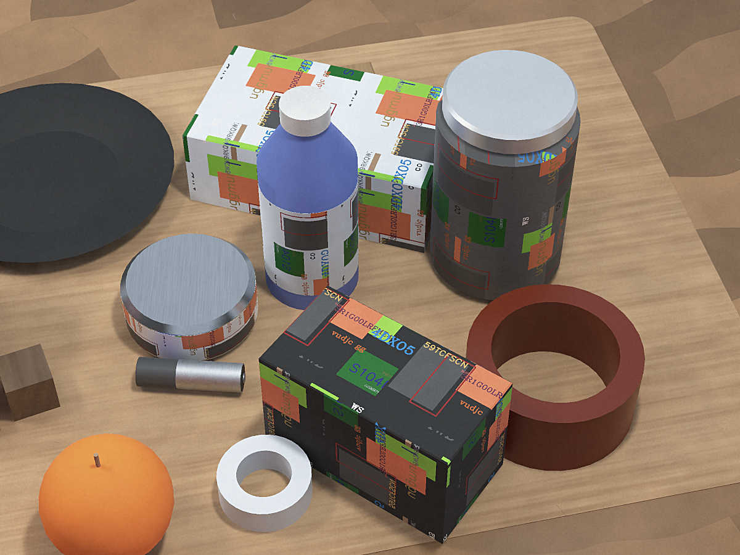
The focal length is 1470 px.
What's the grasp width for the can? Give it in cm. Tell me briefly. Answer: The can has a width of 8.3 centimeters.
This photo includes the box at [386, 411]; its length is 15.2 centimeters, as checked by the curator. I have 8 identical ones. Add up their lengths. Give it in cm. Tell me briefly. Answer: That comes to 121.6 centimeters.
